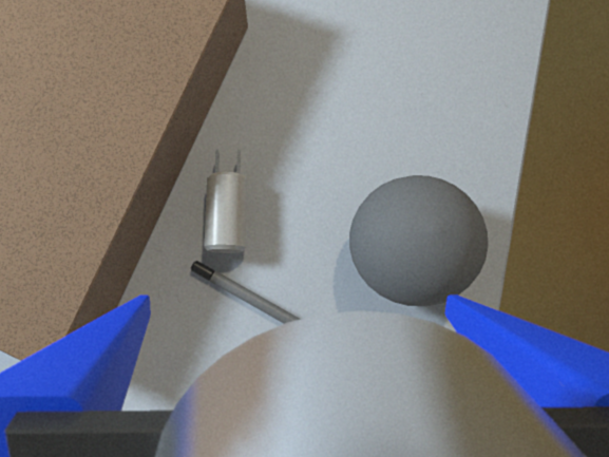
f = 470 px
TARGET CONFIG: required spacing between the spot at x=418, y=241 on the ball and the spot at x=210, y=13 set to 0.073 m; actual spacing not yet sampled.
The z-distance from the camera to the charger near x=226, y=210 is 0.255 m.
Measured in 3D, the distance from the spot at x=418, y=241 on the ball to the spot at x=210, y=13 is 0.16 m.
